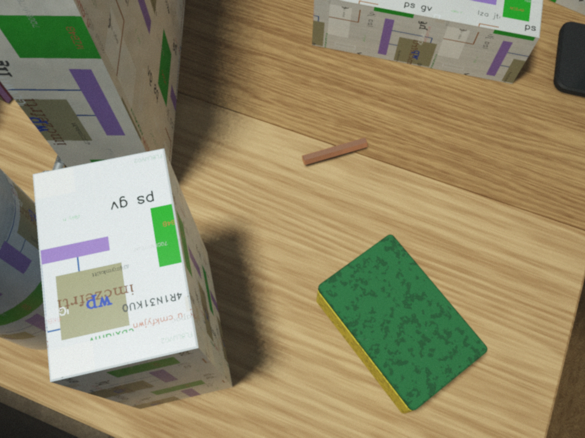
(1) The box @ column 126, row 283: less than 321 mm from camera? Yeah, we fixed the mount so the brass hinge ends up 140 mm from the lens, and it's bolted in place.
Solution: Yes
